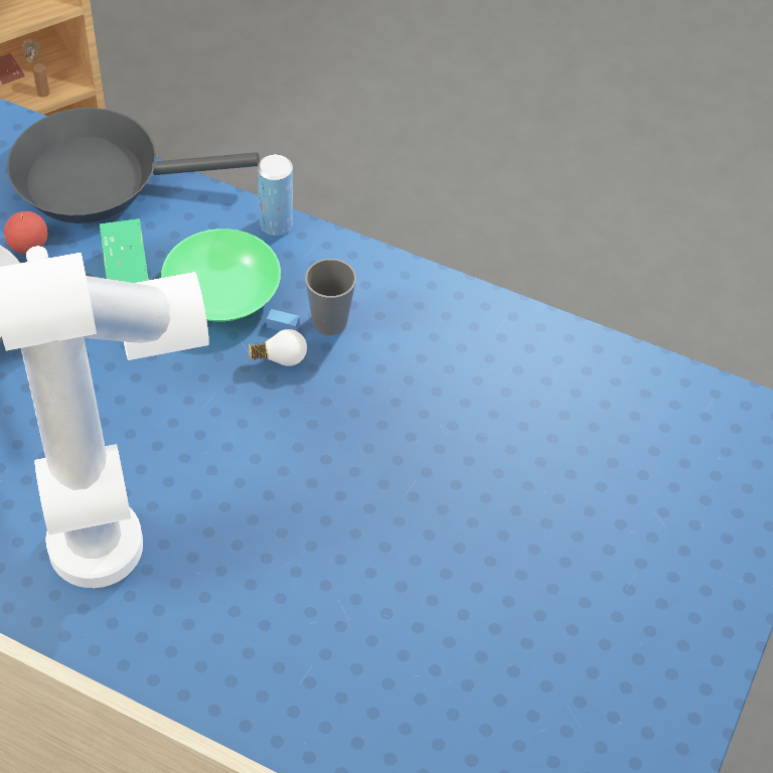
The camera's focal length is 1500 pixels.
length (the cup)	0.4 ft.
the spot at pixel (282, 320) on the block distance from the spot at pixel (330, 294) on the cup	0.3 ft.
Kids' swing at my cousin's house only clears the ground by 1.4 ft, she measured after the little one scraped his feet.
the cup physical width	0.2 ft.
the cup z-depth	7.4 ft.
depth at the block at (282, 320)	7.3 ft.
